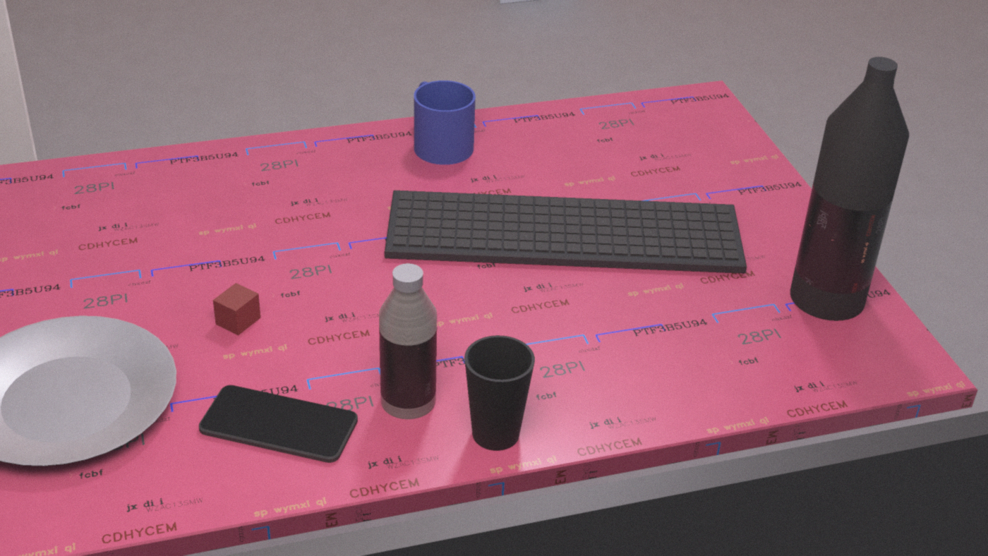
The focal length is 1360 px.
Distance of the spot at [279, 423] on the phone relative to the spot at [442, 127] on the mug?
around 0.53 m
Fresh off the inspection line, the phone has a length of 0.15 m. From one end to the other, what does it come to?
0.15 m
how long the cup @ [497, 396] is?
around 0.12 m
